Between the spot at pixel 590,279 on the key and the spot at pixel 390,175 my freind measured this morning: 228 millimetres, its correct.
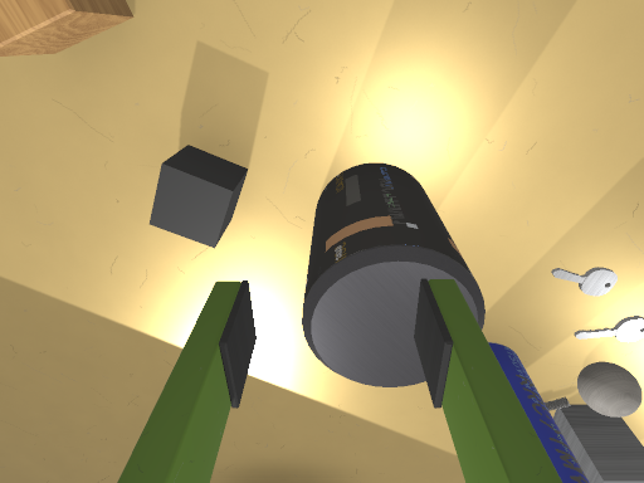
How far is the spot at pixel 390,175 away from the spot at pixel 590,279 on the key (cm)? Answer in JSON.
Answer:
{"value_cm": 22.8}
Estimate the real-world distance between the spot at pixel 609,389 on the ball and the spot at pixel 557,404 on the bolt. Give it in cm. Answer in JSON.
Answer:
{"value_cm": 7.2}
